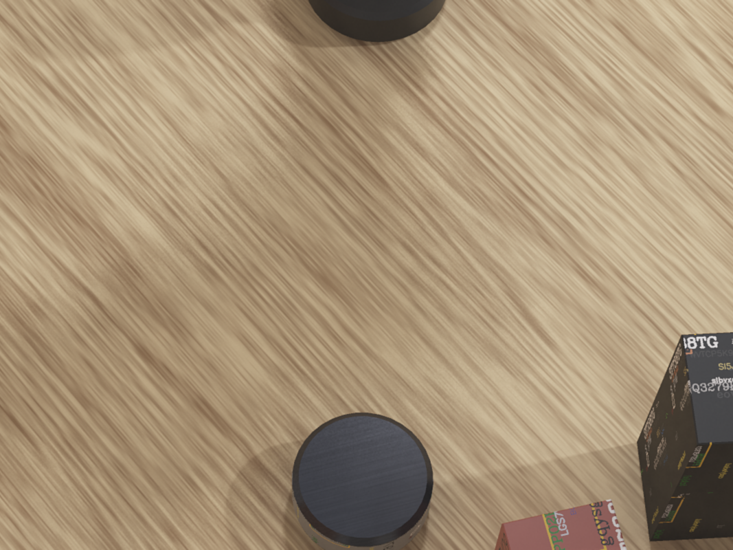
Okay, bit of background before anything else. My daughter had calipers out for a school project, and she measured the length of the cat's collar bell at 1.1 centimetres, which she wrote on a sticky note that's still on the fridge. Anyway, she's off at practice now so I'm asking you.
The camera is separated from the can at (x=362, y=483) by 124 centimetres.
